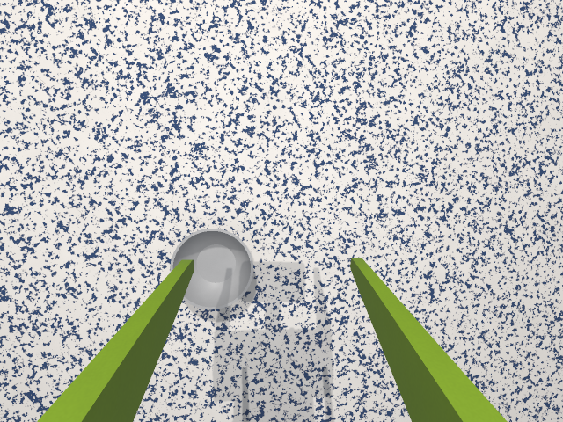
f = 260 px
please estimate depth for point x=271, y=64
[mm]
321

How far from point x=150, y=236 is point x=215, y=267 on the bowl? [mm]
87

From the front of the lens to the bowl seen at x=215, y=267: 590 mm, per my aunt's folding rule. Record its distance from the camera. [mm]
590

